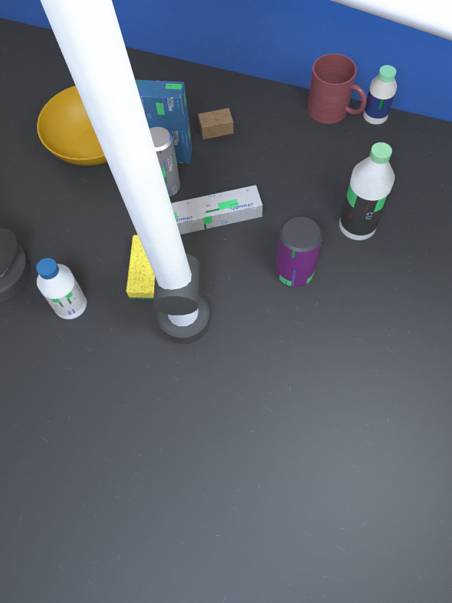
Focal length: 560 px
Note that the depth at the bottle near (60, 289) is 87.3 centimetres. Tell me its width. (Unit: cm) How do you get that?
Distance from the camera = 87.3 cm (given)
Endpoints: (45, 297), (74, 278)
Span in the image = √((74 - 45)² + (297 - 278)²) = 35 px
Physical span = distance from the camera × span in the image / focal length = 87.3 × 35 / 560 = 5.5 cm
